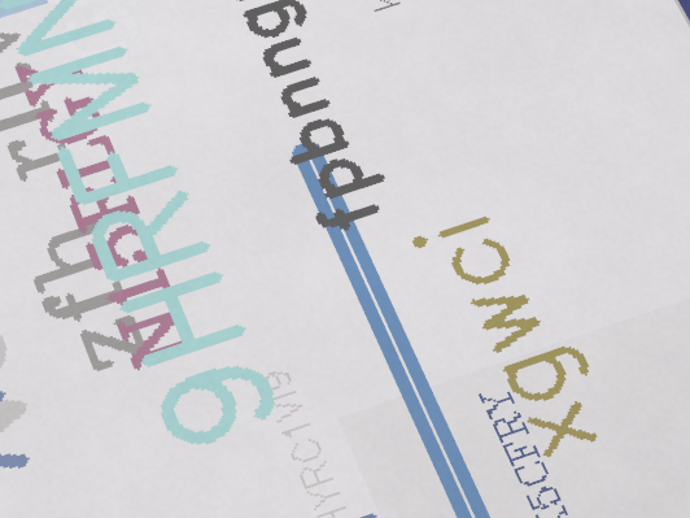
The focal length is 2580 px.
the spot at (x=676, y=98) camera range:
33.6 cm.
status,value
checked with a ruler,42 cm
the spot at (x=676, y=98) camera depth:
42 cm.
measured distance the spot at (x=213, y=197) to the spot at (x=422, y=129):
3.6 cm.
